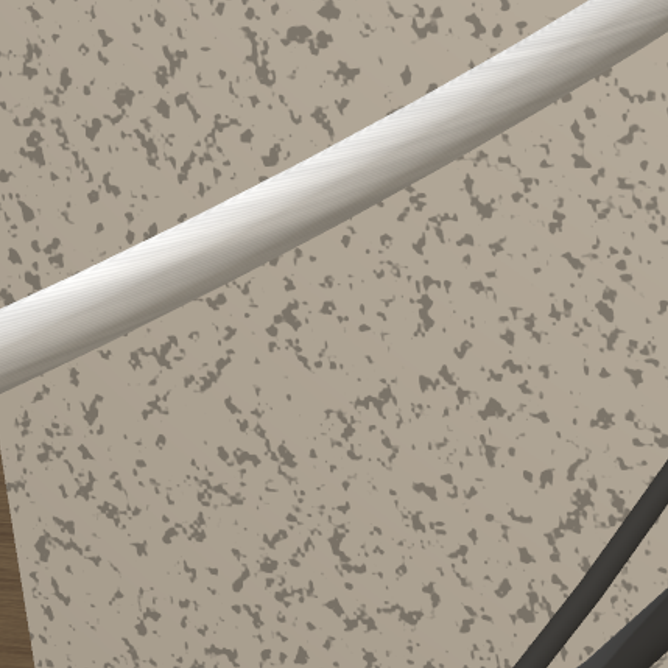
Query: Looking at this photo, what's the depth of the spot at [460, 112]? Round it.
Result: 18 inches
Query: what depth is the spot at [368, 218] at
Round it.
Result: 32 inches
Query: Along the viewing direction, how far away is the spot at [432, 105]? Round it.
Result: 18 inches
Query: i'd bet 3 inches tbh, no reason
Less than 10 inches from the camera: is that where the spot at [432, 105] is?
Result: No
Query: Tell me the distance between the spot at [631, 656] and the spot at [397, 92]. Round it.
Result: 13 inches
